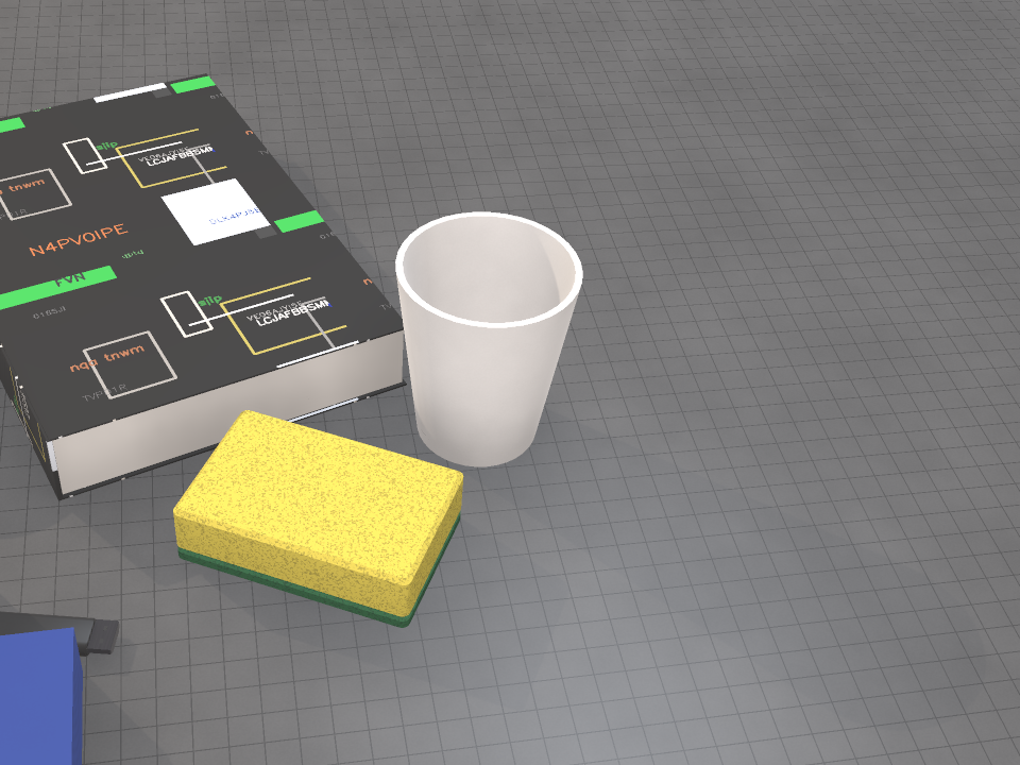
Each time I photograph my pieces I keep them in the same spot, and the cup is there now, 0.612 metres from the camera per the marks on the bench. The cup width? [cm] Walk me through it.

Distance ~ 61.2 cm, as given
Opposite edges: (407, 349), (567, 327)
Size in the image = sqrt((567 - 407)**2 + (349 - 327)**2) = 162 px
Focal length ~ 1440 px
Physical size = distance * size in the image / focal length = 61.2 * 162 / 1440 = 6.9 cm
